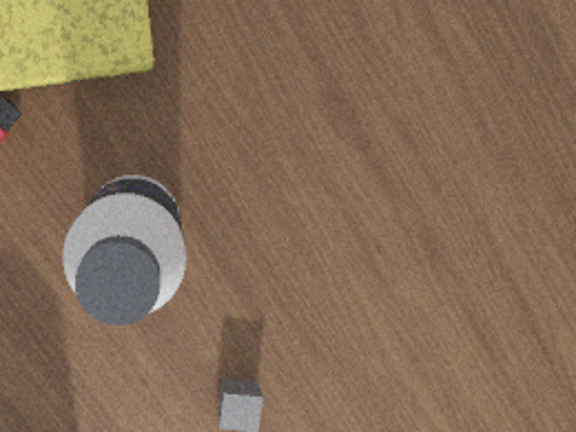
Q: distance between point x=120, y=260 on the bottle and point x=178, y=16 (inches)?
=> A straight line from point x=120, y=260 on the bottle to point x=178, y=16 would be 6.3 inches long.
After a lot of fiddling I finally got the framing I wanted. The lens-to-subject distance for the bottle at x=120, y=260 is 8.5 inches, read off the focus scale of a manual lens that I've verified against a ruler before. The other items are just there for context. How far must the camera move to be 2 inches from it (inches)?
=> It works out to 6.5 inches.
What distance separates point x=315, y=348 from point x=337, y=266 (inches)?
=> The Euclidean distance from point x=315, y=348 to point x=337, y=266 measures 1.9 inches.
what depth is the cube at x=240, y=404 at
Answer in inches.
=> The cube at x=240, y=404 sits 13.7 inches from the camera.
